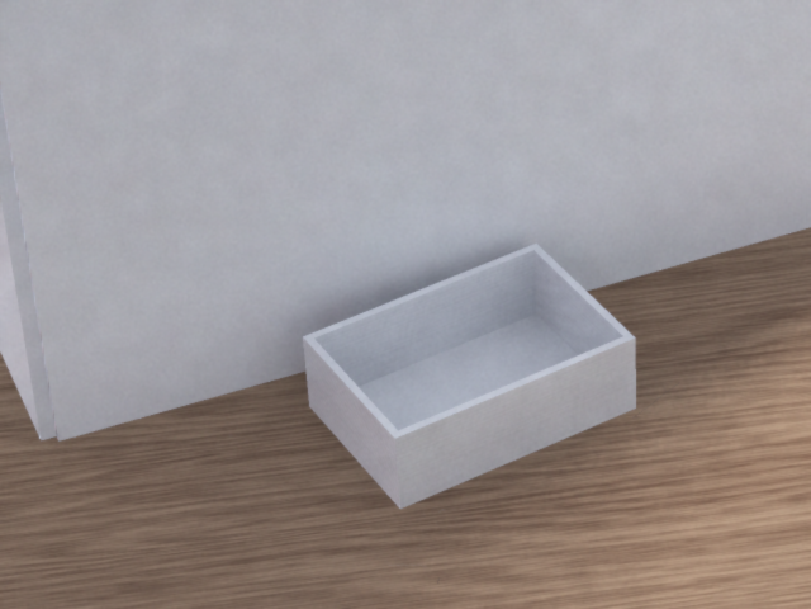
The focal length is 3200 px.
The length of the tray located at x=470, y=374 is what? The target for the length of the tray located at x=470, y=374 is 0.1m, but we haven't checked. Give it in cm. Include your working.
Depth ≈ 133.0 cm
Opposite edges: (332, 431), (608, 313)
Size in the image = sqrt((608 - 332)^2 + (431 - 313)^2) = 300 px
Real size = depth * size in the image / focal length = 133.0 * 300 / 3200 = 12.5 cm
